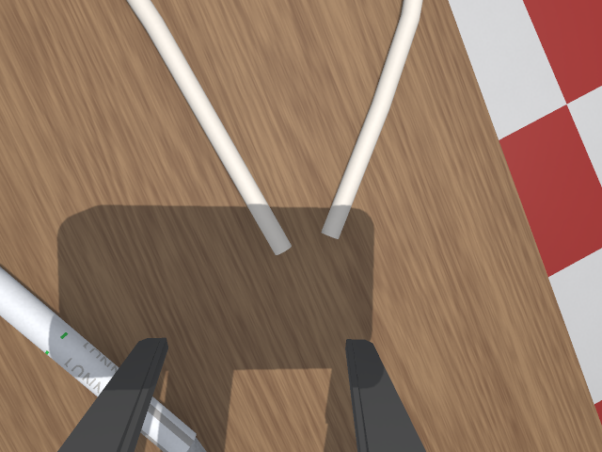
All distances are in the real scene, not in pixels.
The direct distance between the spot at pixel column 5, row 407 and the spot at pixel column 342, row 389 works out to 9.7 cm.
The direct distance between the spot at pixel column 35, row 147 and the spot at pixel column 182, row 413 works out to 8.6 cm.
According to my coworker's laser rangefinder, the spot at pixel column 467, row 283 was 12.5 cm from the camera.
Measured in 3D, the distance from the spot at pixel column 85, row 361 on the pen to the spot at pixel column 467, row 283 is 11.1 cm.
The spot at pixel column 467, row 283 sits 12.5 cm from the camera.
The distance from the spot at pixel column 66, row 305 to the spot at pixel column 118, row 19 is 8 cm.
